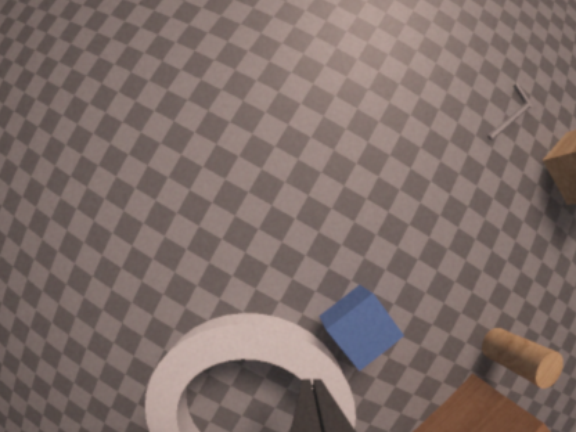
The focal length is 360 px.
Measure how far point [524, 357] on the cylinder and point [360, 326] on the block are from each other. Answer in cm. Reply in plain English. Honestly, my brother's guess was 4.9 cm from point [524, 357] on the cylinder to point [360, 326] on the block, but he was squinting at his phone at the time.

Straight-line distance, point [524, 357] on the cylinder to point [360, 326] on the block: 9.3 cm.

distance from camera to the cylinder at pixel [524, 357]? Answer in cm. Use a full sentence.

The depth at the cylinder at pixel [524, 357] is 14.9 cm.

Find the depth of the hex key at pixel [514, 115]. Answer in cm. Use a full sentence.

The hex key at pixel [514, 115] sits 19.4 cm from the camera.

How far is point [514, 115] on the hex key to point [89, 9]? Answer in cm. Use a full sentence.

Between point [514, 115] on the hex key and point [89, 9], the distance is 29.2 cm.

